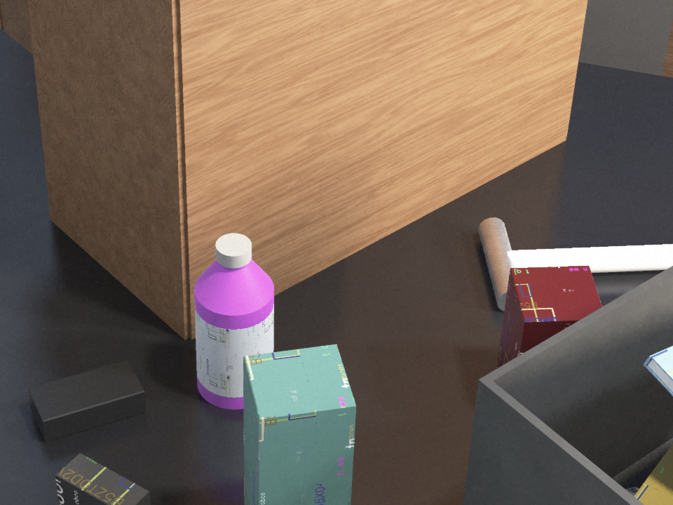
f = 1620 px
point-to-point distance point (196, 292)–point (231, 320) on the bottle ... 4 cm.
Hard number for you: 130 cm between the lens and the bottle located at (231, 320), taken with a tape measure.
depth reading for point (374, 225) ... 153 cm.
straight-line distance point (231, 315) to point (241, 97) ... 18 cm.
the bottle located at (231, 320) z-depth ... 130 cm.
